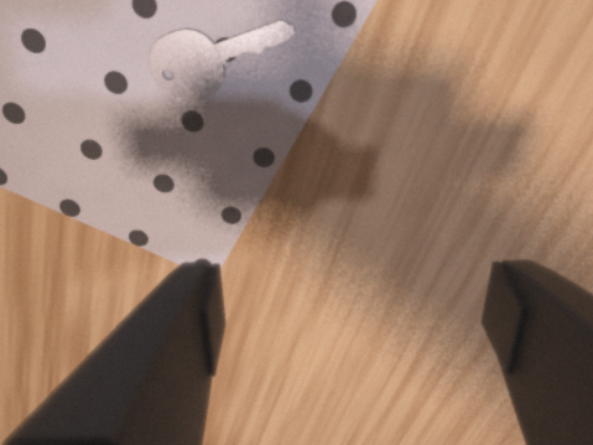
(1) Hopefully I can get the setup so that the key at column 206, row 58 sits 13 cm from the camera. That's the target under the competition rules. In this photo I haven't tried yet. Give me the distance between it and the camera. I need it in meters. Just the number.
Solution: 0.171
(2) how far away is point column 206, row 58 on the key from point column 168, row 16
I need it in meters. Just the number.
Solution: 0.018
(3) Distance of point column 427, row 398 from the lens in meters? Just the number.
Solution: 0.26
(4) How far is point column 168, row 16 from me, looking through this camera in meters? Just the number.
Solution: 0.167
